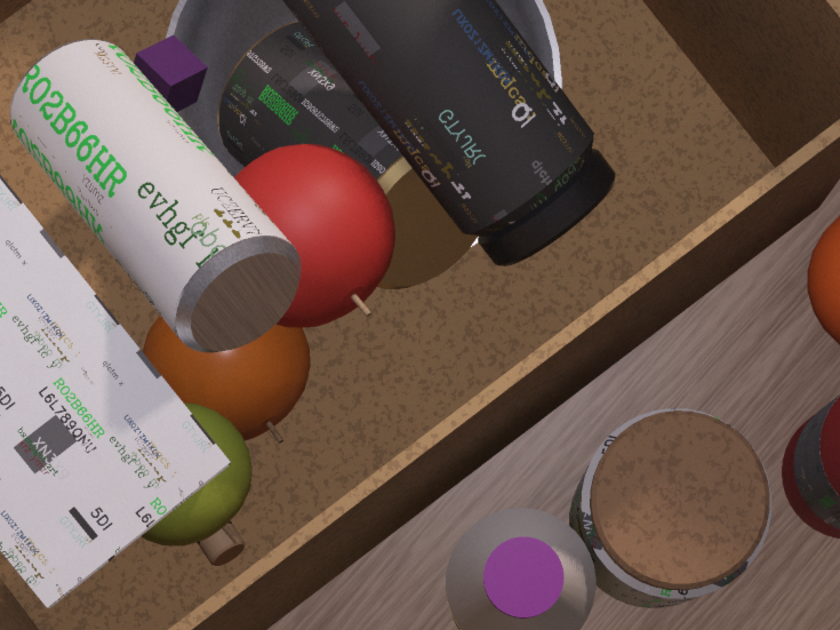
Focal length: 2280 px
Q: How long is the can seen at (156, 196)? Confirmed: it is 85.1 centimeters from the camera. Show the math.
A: Distance from the camera ≈ 85.1 cm (your figure)
Edges: (41, 58), (267, 330)
Apparent size = √((267 − 41)² + (330 − 58)²) = 354 px
Actual size = distance from the camera × apparent size / focal length = 85.1 × 354 / 2280 = 13.2 cm
